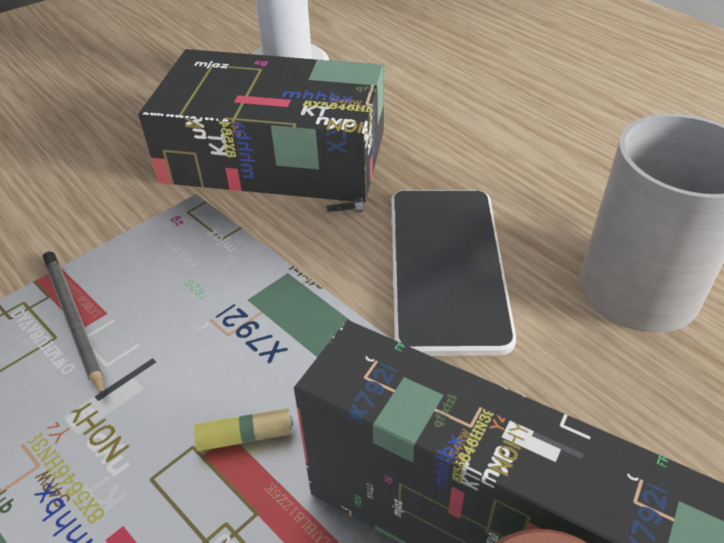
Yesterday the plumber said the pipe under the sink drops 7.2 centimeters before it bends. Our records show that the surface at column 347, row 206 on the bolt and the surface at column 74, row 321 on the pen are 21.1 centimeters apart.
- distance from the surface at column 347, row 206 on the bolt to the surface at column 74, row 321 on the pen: 21.1 centimeters.
